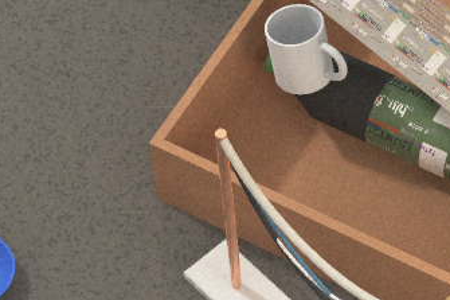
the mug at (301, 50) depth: 2.79 meters
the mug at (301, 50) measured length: 0.11 meters
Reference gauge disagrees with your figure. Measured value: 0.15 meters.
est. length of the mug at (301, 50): 0.15 meters
